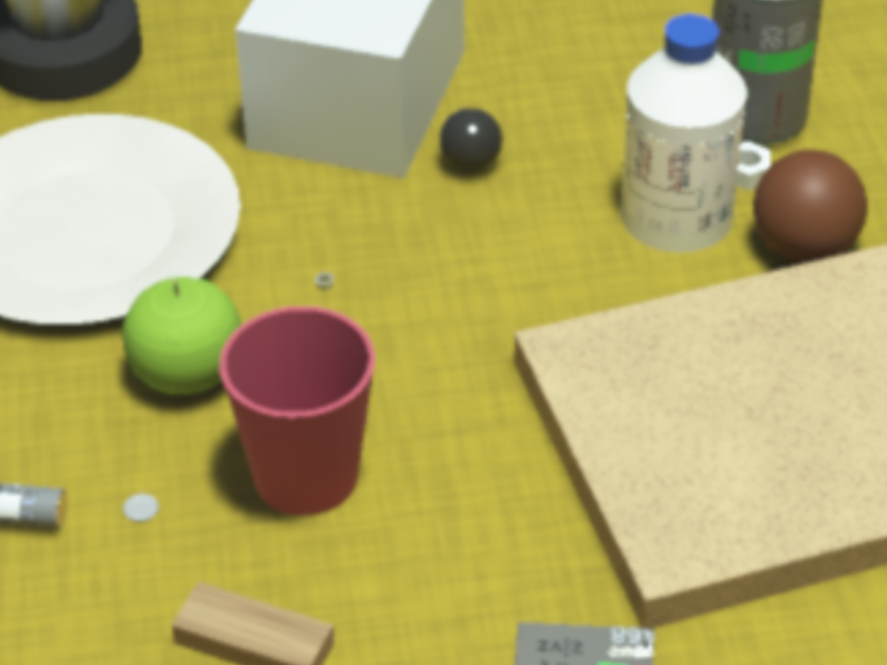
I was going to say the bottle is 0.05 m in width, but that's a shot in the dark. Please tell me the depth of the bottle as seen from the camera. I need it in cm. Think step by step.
Physical size ≈ 6.6 cm
Endpoints: (625, 129), (740, 136)
Size in pixels = √((740 − 625)² + (136 − 129)²) = 115 px
Focal length ≈ 2200 px
Distance = focal length × physical size ÷ size in pixels = 2200 × 6.6 ÷ 115 = 126.3 cm
